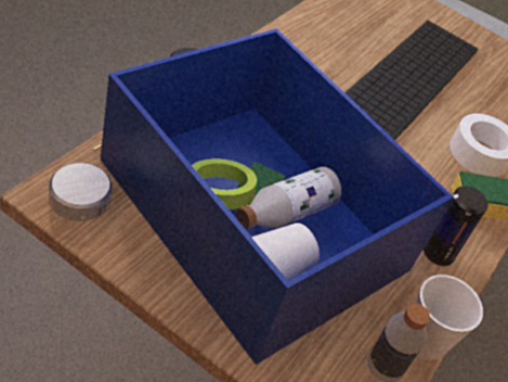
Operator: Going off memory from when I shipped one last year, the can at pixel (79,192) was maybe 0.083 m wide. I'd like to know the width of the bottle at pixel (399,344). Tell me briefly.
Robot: Just about 0.05 m.
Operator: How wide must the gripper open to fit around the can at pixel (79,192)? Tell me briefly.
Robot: 0.082 m, roughly.
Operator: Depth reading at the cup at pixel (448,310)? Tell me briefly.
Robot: Roughly 1.042 m.
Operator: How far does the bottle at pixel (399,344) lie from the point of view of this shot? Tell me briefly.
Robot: Maybe 0.927 m.
